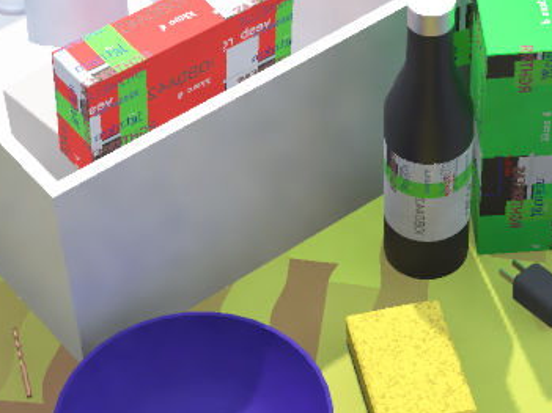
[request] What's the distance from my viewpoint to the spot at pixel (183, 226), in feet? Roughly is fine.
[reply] Around 4 ft.
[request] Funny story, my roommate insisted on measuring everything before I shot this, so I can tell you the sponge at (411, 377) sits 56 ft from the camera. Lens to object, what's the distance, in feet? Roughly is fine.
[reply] I think there's been a mix-up: it looks like 4 ft, not 56 ft.
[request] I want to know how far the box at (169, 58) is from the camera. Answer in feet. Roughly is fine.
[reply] 4 ft or so.
